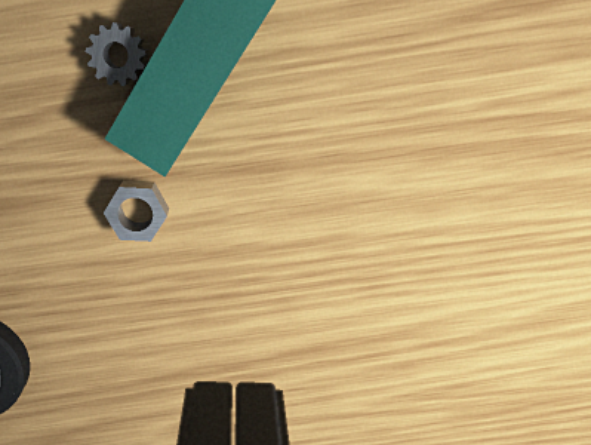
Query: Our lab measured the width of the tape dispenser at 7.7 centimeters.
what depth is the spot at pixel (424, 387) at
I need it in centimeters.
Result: 48.6 centimeters
